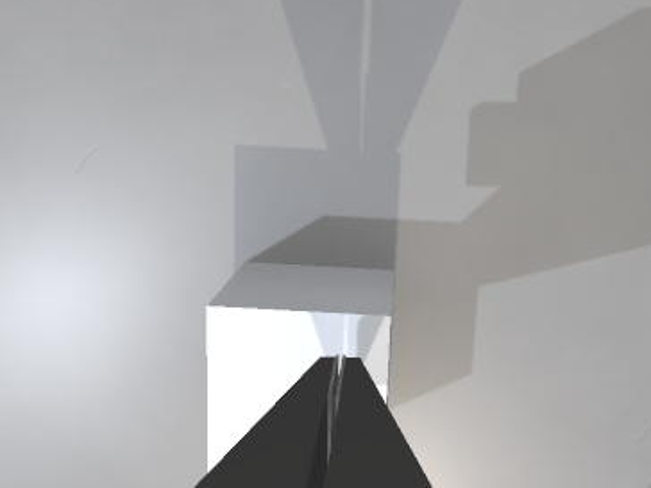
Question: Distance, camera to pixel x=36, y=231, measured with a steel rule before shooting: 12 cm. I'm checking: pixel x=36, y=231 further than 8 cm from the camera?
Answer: yes

